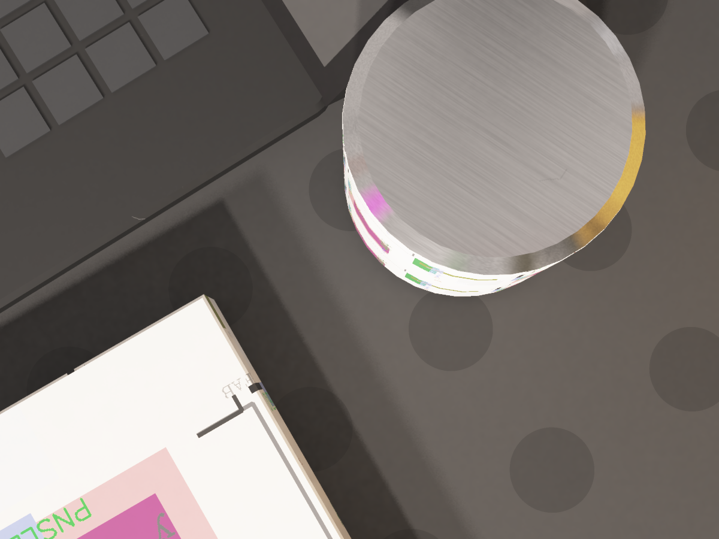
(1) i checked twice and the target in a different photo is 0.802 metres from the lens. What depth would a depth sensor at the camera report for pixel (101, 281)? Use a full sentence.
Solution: The range from the camera to pixel (101, 281) is 0.464 metres.
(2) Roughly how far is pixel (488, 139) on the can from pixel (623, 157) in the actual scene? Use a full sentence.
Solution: In the real scene, pixel (488, 139) on the can and pixel (623, 157) are separated by 0.033 metres, point to point.
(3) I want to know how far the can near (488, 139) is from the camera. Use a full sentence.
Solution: Along the camera's viewing axis, the can near (488, 139) is 0.356 metres out.
